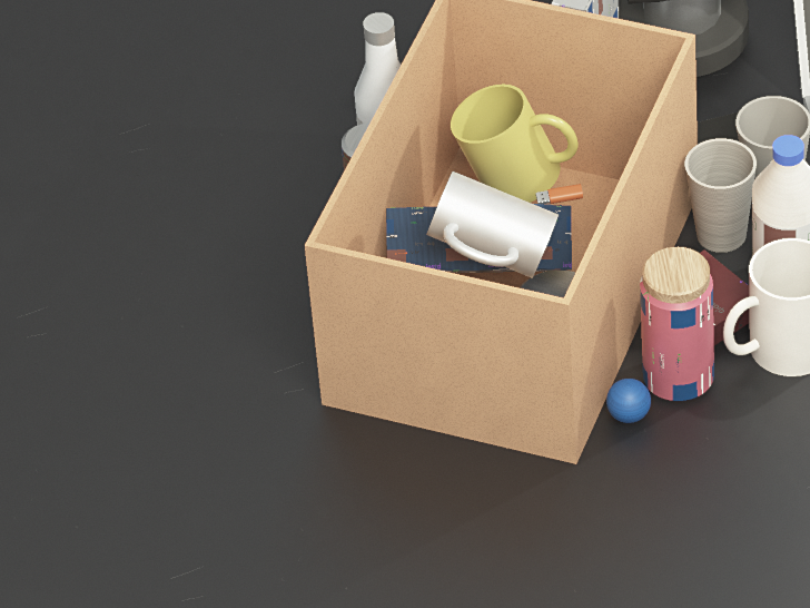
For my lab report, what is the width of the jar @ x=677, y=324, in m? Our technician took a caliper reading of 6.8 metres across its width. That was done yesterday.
That 6.8 metres doesn't fit this picture. I'd estimate 0.07 metres.
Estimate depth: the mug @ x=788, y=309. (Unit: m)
Roughly 4.13 metres from the viewpoint.
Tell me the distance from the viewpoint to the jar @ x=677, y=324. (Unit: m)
Somewhere near 4.09 metres.
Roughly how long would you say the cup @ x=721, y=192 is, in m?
That's around 0.11 metres.
